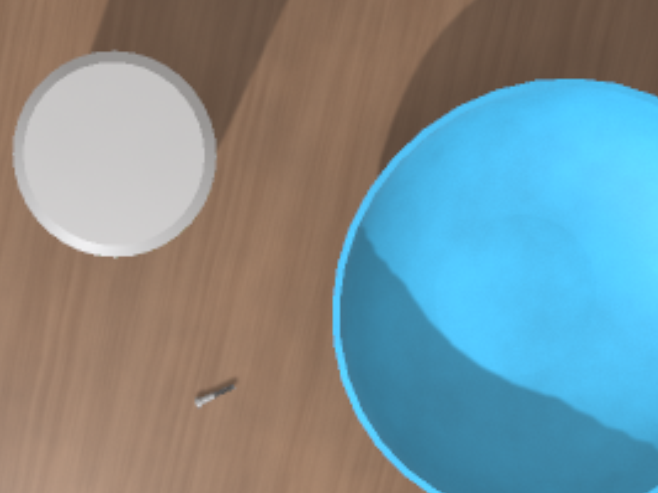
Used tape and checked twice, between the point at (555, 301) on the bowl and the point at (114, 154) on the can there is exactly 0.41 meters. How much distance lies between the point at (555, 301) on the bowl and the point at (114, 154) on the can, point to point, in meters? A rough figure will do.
I get 0.41 meters.
